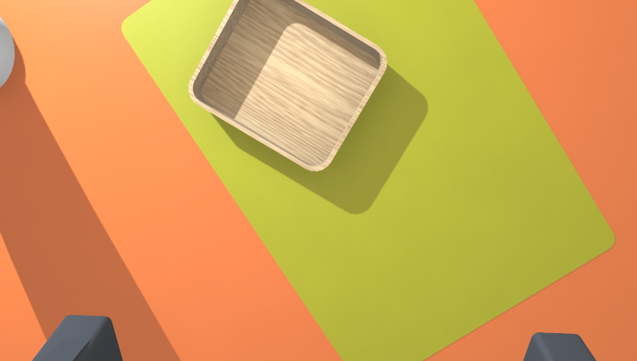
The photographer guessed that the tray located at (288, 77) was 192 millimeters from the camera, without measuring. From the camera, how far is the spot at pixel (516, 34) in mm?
378 mm
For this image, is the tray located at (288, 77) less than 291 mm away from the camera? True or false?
False
